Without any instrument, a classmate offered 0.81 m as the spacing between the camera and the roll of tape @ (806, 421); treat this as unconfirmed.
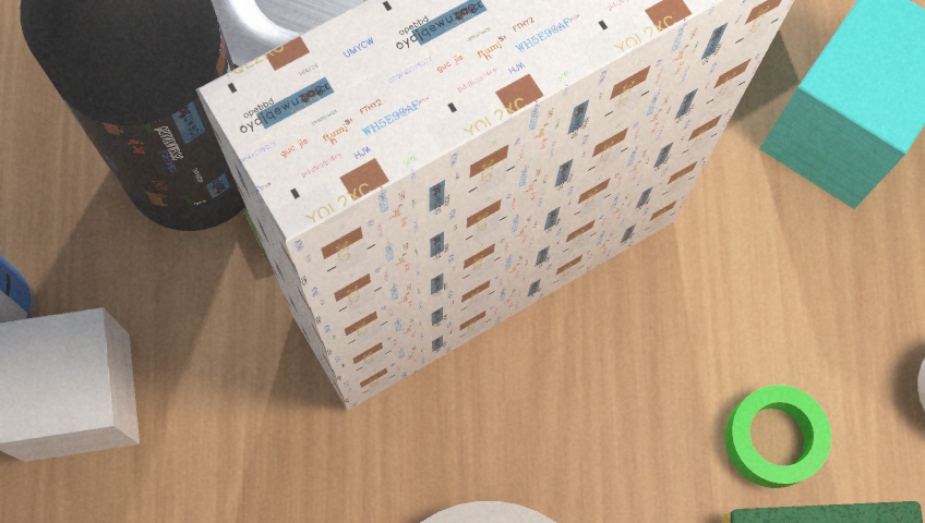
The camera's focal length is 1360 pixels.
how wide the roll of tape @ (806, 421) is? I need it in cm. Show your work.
Distance from the camera ≈ 68.0 cm
Edges: (731, 459), (824, 413)
Span in pixels = √((824 - 731)² + (459 - 413)²) = 104 px
True span = distance from the camera × span in pixels / focal length = 68.0 × 104 / 1360 = 5.2 cm
